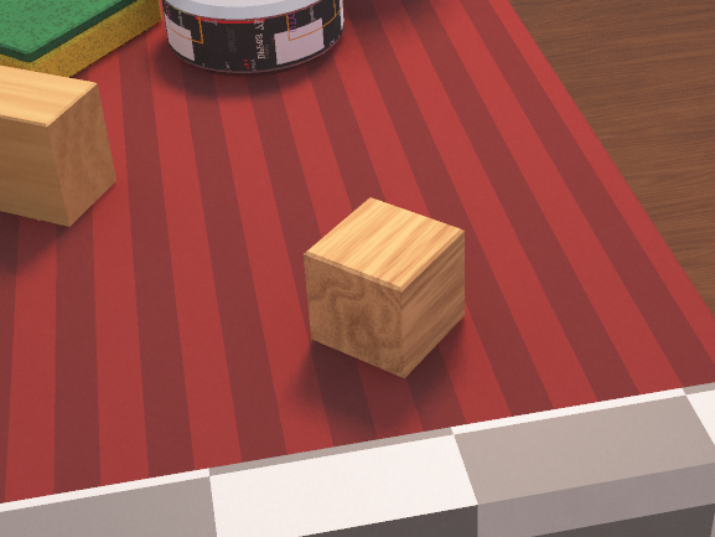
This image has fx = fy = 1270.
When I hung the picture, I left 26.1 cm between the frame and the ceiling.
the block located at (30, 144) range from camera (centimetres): 47.6
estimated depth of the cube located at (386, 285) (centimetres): 39.5
